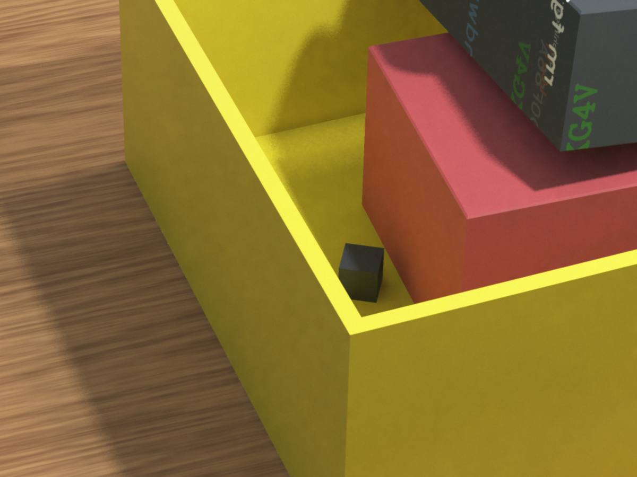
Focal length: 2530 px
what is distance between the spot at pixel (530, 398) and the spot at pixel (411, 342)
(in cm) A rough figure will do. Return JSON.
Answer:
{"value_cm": 6}
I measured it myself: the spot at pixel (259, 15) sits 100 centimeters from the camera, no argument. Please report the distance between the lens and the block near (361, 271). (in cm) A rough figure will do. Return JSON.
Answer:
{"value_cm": 95}
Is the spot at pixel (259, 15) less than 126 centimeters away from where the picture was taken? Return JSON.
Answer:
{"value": true}
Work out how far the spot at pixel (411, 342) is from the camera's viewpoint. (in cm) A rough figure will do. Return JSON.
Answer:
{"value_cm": 80}
